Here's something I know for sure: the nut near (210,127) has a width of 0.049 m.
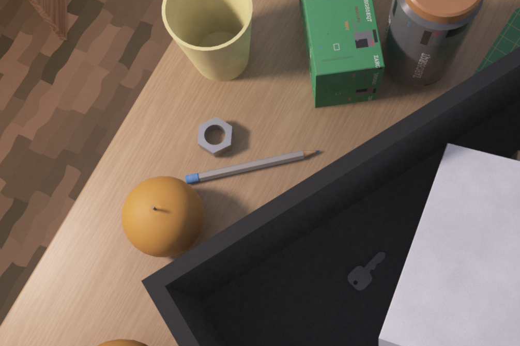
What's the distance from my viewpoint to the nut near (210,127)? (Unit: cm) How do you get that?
Actual size ≈ 4.9 cm (from the question)
Edges: (198, 145), (232, 129)
Size in the image = √((232 - 198)² + (145 - 129)²) = 38 px
Focal length ≈ 690 px
Distance from the camera = focal length · actual size / size in the image = 690 · 4.9 / 38 = 89.0 cm
